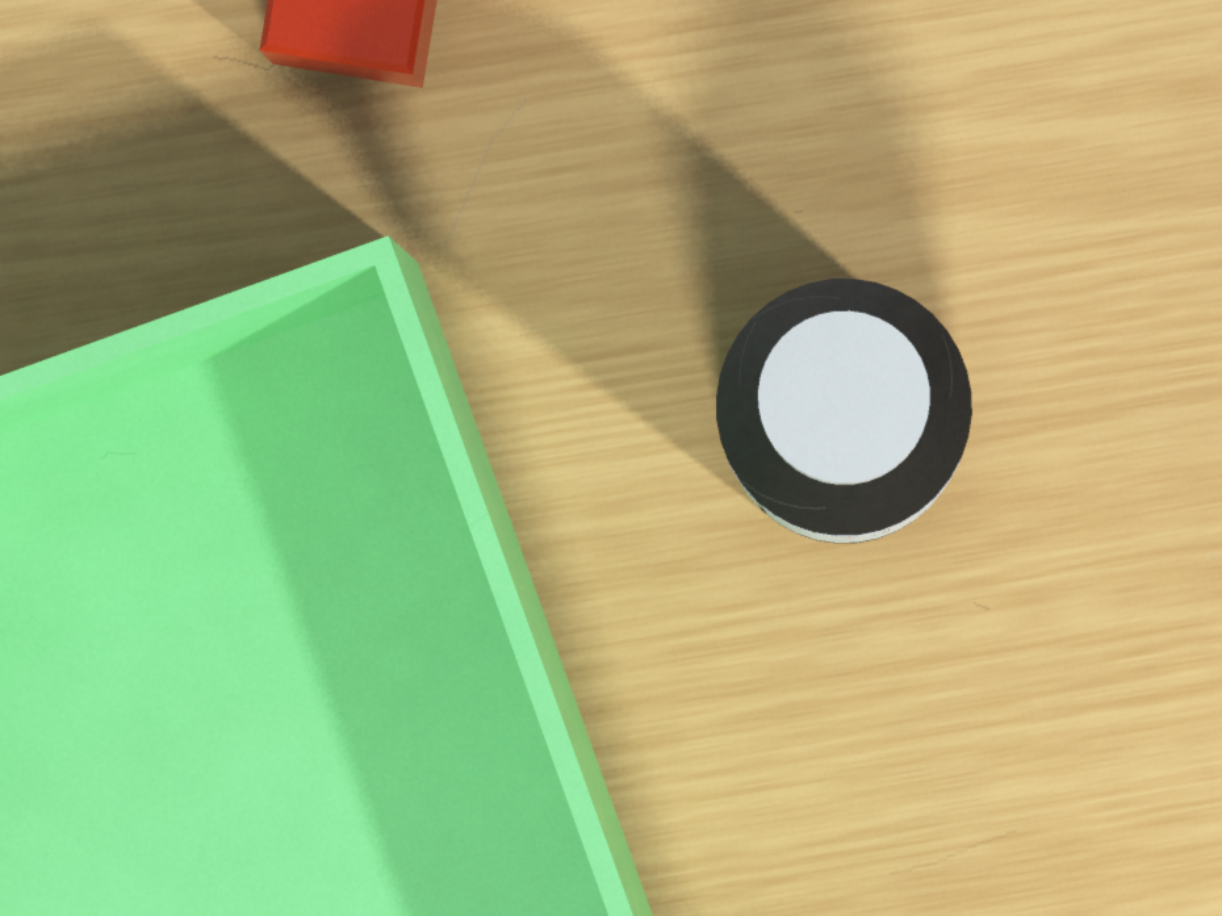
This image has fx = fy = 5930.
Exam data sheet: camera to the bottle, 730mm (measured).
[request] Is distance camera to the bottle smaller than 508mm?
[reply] No.
